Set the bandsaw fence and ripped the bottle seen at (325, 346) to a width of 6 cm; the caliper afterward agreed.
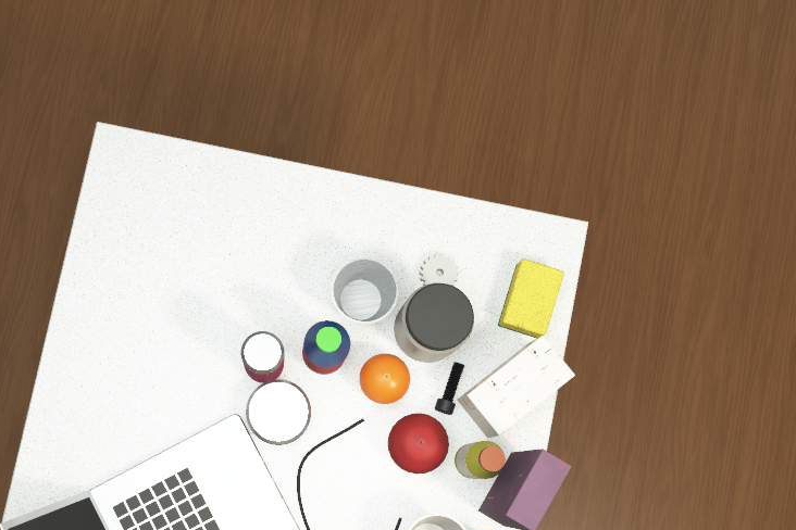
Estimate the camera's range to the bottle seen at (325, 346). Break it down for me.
Real span: about 6.0 cm (as stated)
Edges: (302, 347), (349, 347)
Span in the image = 349 - 302 = 47 px
Focal length: about 1120 px
Depth = focal length * real span / span in the image = 1120 * 6.0 / 47 = 143.0 cm
